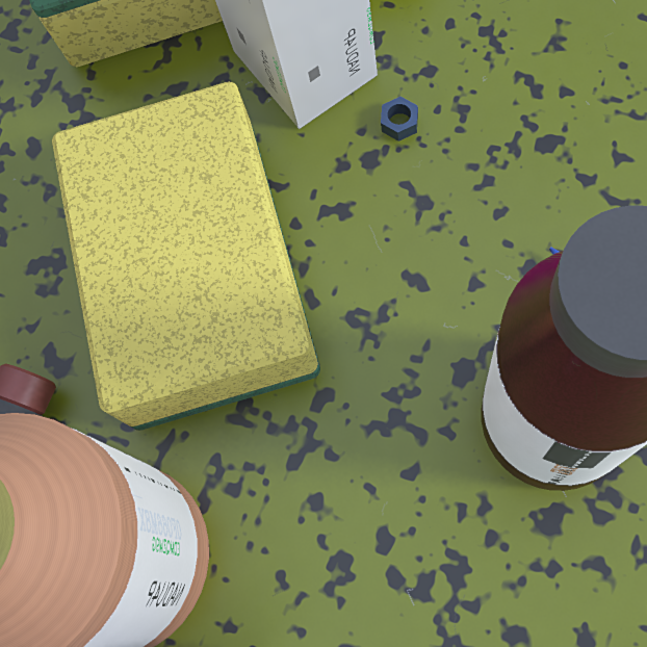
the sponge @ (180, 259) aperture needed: 0.07 metres
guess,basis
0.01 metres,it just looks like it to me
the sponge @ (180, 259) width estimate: 0.07 metres
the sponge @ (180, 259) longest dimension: 0.1 metres
